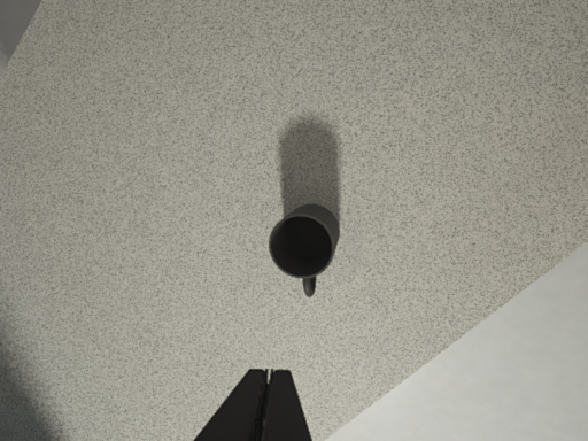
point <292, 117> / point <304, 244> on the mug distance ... 17.6 cm.
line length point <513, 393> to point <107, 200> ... 148.2 cm.
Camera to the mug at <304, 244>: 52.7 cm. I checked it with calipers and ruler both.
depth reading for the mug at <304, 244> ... 52.7 cm.
